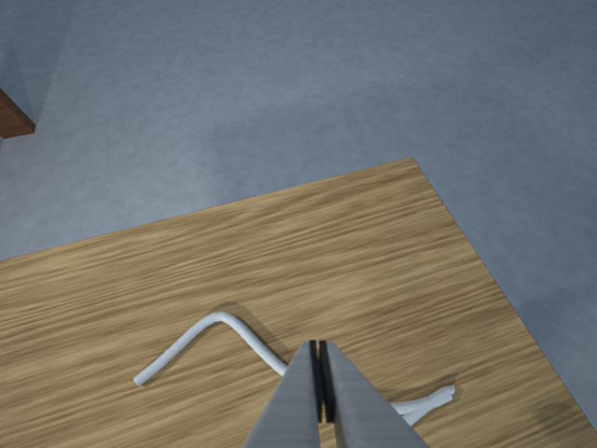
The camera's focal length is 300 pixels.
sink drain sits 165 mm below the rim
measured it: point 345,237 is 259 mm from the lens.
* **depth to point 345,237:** 259 mm
